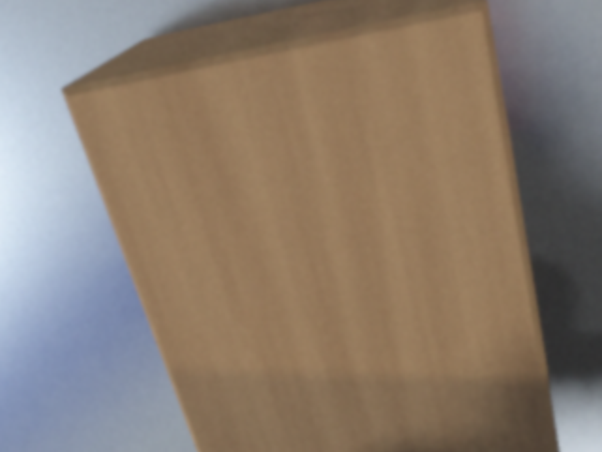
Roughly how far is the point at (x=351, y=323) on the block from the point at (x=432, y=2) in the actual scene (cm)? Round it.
3
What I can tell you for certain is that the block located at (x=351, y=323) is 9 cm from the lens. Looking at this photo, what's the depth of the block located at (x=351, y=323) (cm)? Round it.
9
